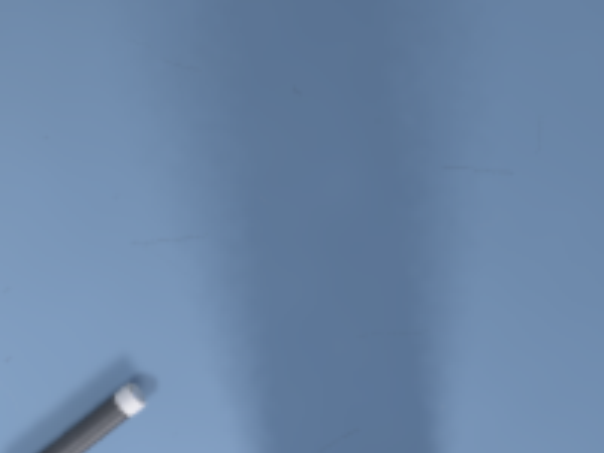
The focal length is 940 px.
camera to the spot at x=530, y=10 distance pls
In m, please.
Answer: 0.399 m
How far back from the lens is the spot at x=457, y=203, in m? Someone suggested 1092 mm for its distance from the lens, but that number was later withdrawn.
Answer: 0.423 m
